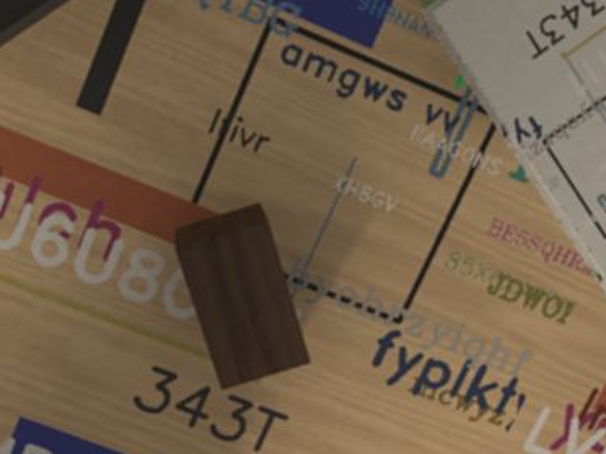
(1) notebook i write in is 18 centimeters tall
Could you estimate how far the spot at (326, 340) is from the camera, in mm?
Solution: 285 millimetres
